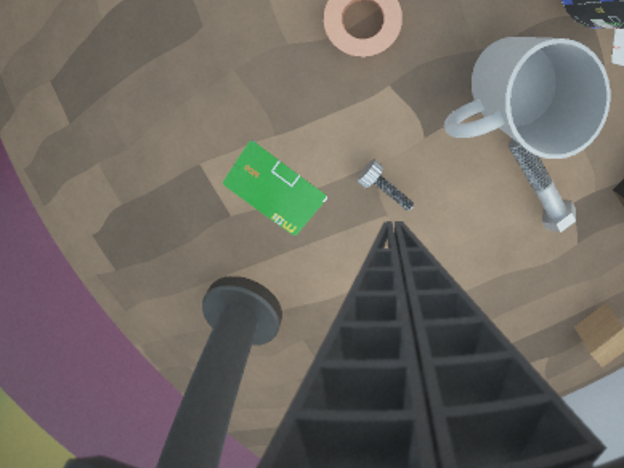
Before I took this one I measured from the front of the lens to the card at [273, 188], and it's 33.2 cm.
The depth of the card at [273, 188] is 33.2 cm.
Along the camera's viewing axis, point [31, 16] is 27.9 cm out.
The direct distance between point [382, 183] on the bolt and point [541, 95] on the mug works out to 15.8 cm.
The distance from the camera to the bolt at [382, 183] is 29.9 cm.
